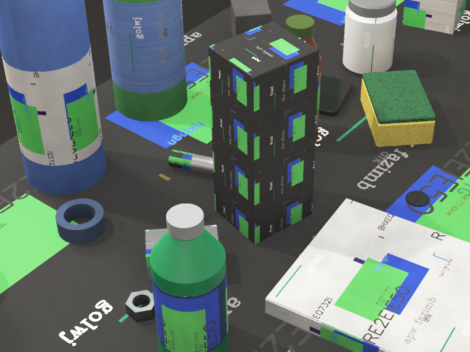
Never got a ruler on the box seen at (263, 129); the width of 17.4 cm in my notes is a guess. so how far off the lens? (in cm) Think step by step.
Real span ≈ 10.0 cm
Edges: (212, 135), (315, 131)
Apparent span = √((315 − 212)² + (135 − 131)²) = 103 px
Focal length ≈ 940 px
Distance from the camera = focal length × real span ÷ apparent span = 940 × 10.0 ÷ 103 = 91.3 cm
